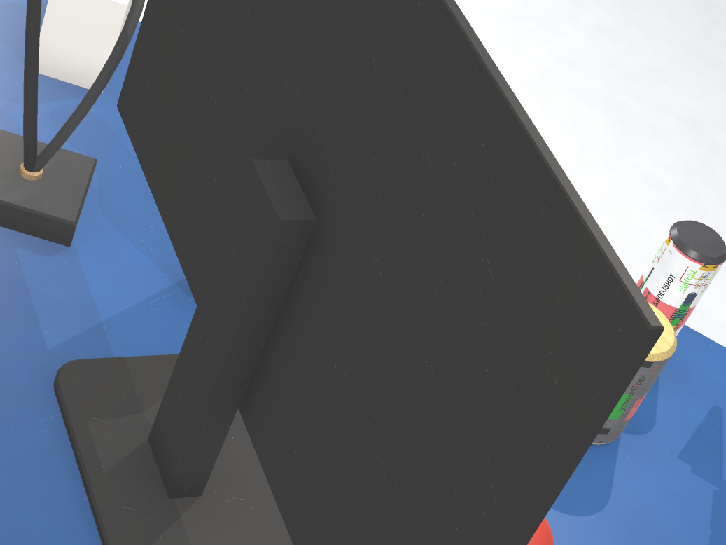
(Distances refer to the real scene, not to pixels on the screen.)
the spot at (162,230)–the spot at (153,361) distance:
0.164m
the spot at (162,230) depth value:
1.377m
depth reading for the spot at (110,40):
1.445m
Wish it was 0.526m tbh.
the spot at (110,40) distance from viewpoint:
1.445m
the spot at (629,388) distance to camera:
1.312m
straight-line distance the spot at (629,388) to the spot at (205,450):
0.369m
